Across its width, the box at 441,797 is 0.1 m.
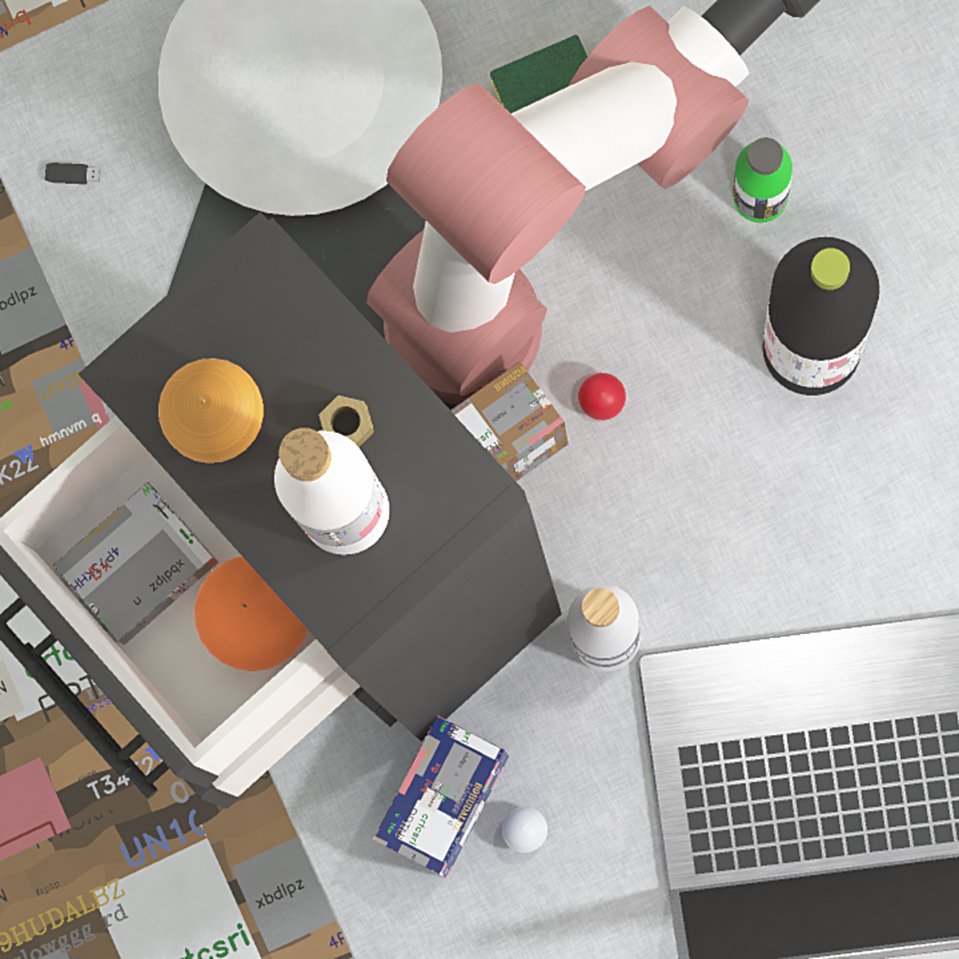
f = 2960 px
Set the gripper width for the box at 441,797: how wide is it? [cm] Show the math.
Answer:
Real size = 10.0 cm (from the question)
No estimate is needed, so the answer is 10.0 cm.
